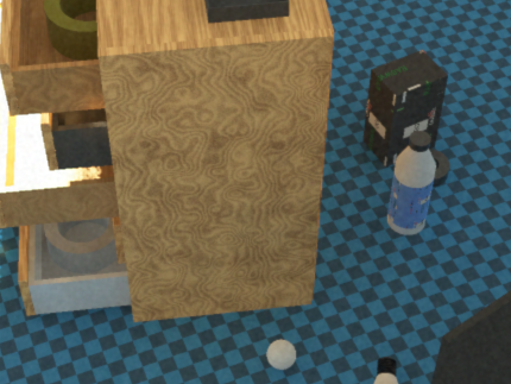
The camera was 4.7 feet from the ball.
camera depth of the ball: 4.7 feet
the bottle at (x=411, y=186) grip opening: 0.2 feet
